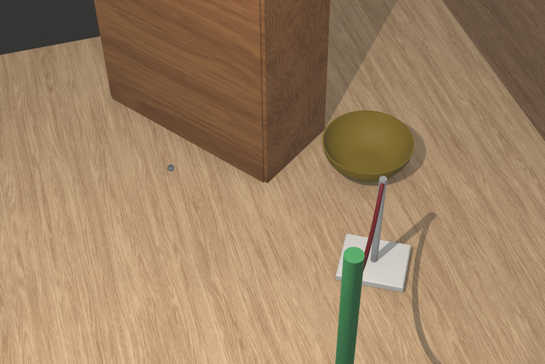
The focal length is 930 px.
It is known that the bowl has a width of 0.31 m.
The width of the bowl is 0.31 m.
